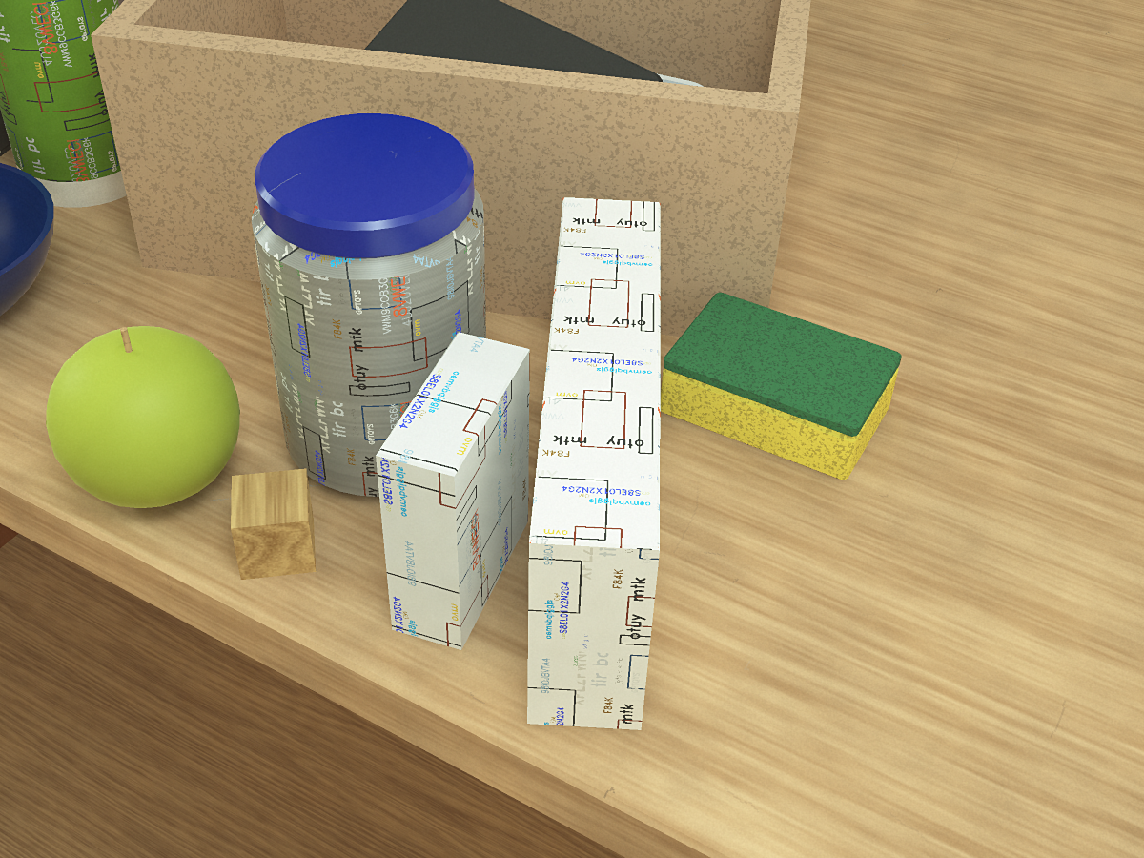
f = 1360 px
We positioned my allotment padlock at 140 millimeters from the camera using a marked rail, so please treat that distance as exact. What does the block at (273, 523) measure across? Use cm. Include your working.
Distance from the camera ≈ 49.7 cm
Opposite edges: (230, 528), (313, 520)
Span in the image = √((313 - 230)² + (528 - 520)²) = 83 px
Physical span = distance from the camera × span in the image / focal length = 49.7 × 83 / 1360 = 3.0 cm
